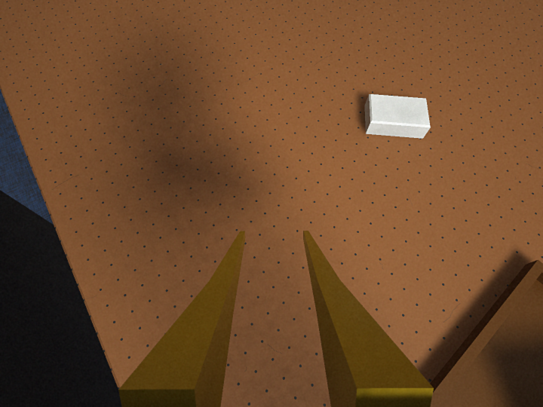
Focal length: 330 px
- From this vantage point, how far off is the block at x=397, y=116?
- around 279mm
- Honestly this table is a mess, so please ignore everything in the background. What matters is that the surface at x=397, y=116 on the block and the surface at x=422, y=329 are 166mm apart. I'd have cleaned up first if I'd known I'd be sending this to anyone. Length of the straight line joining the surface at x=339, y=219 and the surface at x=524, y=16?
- around 328mm
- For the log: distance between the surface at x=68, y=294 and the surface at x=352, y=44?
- around 786mm
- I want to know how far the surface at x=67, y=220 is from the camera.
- around 250mm
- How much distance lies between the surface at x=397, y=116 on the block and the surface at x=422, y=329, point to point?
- 166mm
